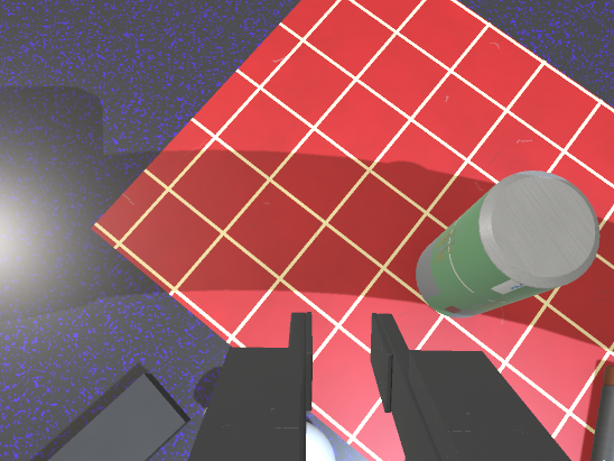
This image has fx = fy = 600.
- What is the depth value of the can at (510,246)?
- 259 millimetres
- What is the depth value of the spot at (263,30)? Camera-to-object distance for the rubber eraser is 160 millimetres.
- 430 millimetres
